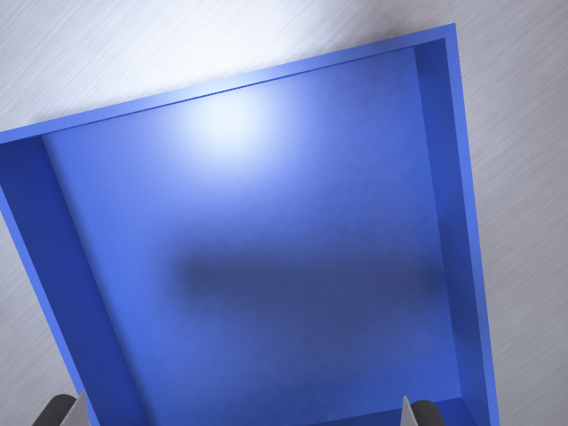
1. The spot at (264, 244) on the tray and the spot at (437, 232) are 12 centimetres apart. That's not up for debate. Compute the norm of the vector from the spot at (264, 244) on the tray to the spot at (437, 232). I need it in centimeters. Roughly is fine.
12 centimetres
